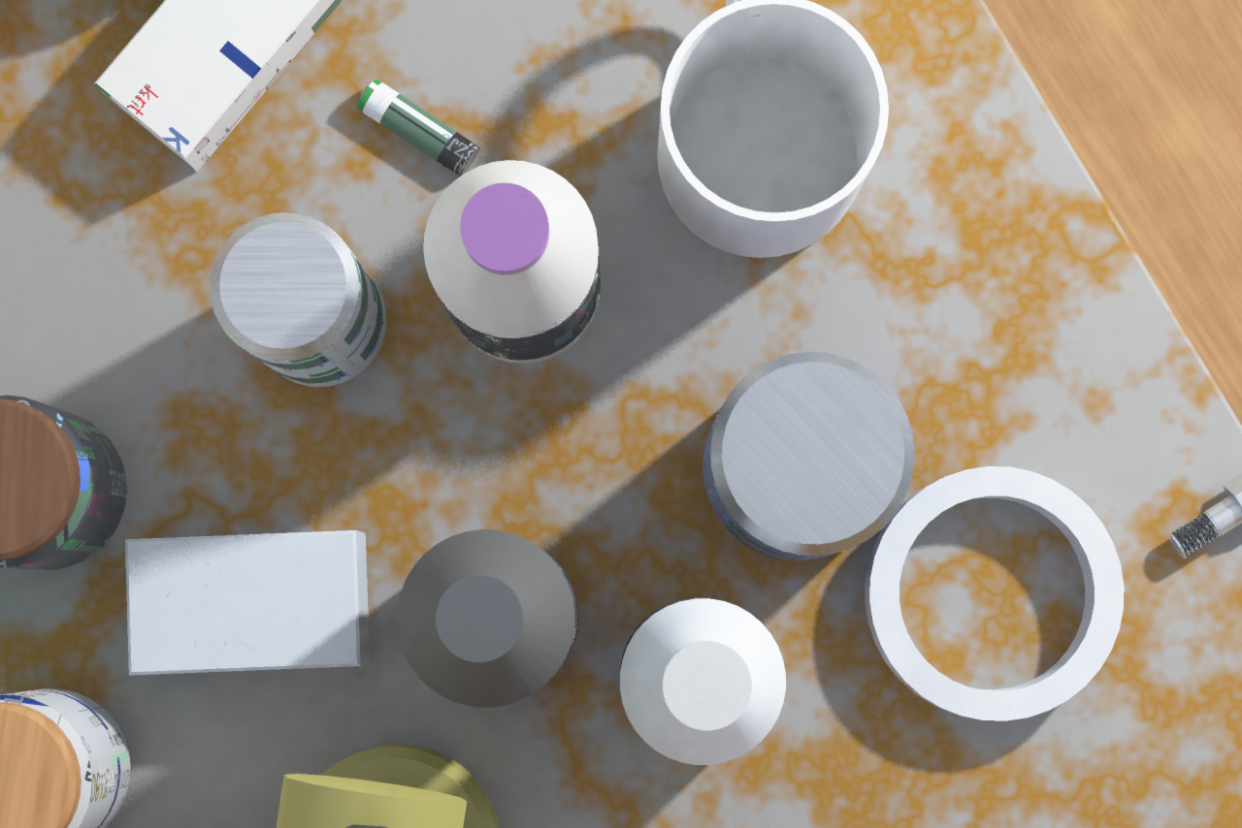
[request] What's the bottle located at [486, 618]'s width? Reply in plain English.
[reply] The width of the bottle located at [486, 618] is 2.5 in.
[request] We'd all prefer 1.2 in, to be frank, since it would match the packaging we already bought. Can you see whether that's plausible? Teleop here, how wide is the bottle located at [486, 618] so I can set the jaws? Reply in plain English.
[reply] For the bottle located at [486, 618], the width is 2.5 in.
